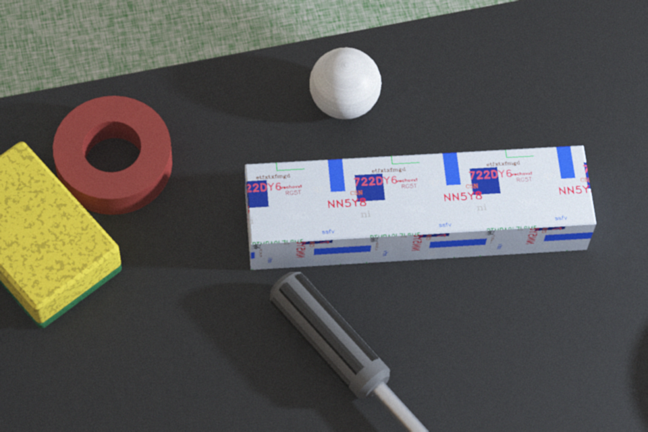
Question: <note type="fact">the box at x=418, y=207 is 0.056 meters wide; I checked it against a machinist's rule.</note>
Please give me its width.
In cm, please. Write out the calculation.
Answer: Real span ≈ 5.6 cm (as stated)
So the width is 5.6 cm.
